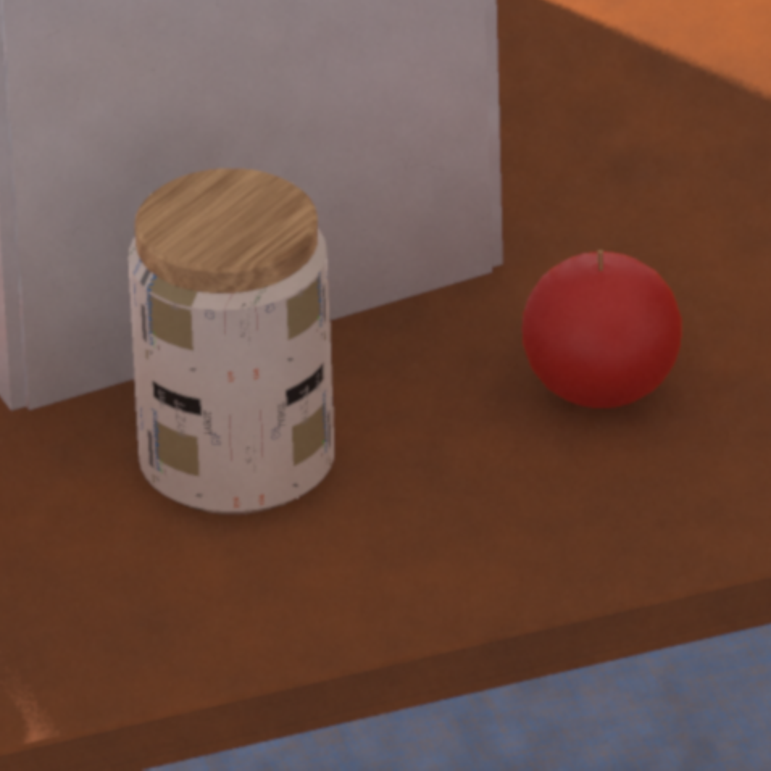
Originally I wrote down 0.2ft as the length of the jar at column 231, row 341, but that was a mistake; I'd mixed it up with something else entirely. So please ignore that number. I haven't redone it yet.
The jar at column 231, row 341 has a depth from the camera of 12.2ft.
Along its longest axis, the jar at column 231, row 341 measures 0.5ft.
